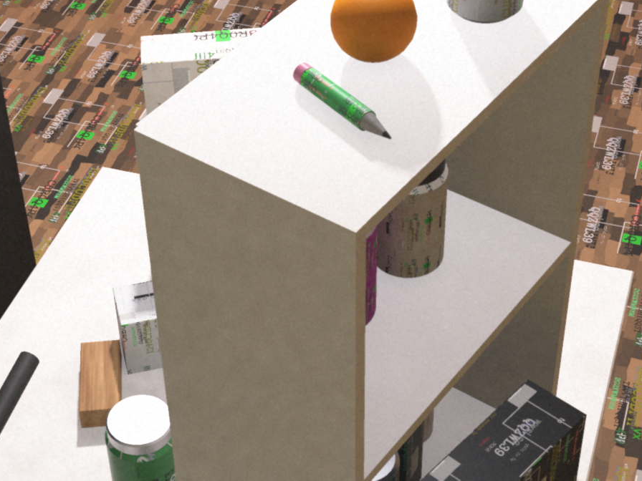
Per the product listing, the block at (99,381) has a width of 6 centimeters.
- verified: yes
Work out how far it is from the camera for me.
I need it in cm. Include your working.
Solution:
Real size = 6.0 cm, as given
Edge pixels: (79, 383), (121, 383)
Size in the image = 121 - 79 = 42 px
Focal length ~ 1450 px
Depth = focal length * real size / size in the image = 1450 * 6.0 / 42 = 207.1 cm
